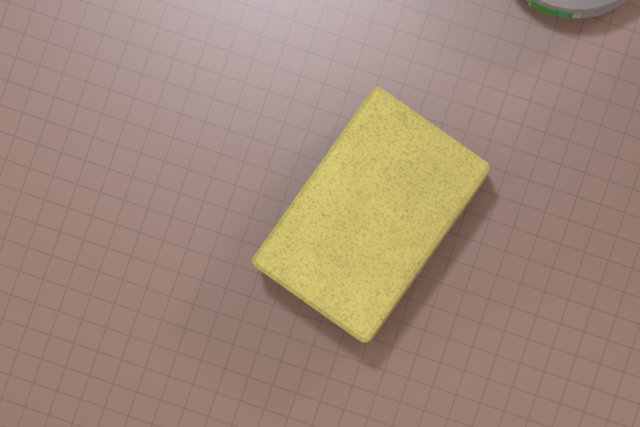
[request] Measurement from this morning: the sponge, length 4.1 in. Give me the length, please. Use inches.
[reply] 4.1 in
